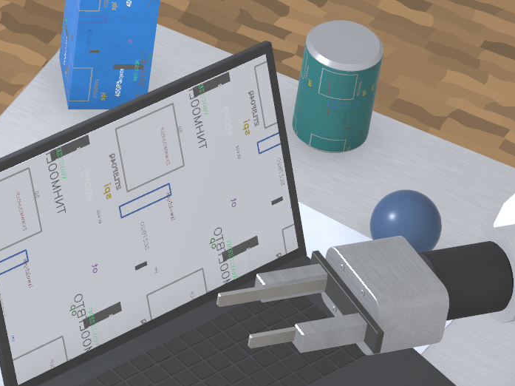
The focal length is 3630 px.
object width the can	7 cm
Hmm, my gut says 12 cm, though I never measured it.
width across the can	7 cm
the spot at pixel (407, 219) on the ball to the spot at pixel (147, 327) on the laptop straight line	27 cm
